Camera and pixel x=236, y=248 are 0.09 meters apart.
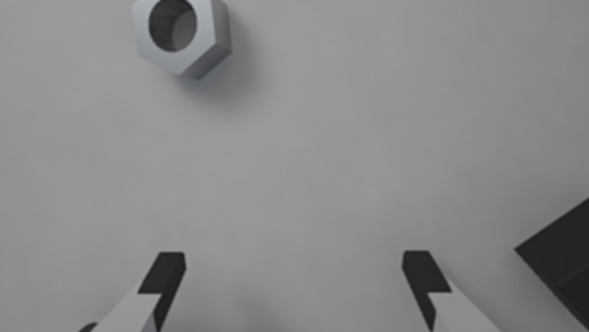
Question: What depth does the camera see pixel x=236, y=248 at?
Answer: 0.09 meters

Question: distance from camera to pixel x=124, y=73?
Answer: ~0.092 meters

